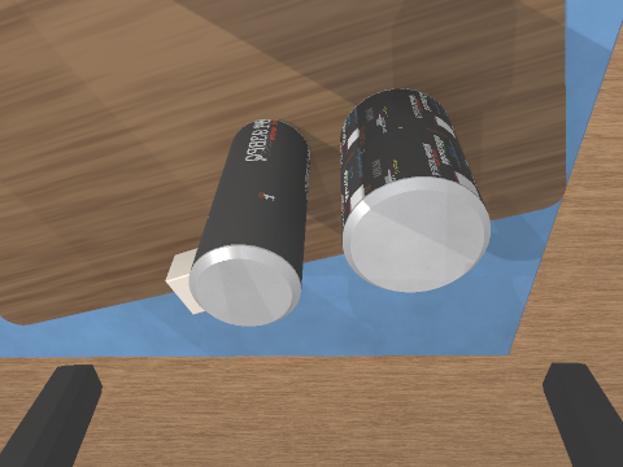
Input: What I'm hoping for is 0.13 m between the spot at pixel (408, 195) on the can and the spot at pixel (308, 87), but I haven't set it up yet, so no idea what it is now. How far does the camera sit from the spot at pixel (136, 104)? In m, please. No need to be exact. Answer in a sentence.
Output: Its depth is about 0.32 m.
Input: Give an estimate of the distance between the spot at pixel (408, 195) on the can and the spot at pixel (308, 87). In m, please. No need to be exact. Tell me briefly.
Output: roughly 0.12 m
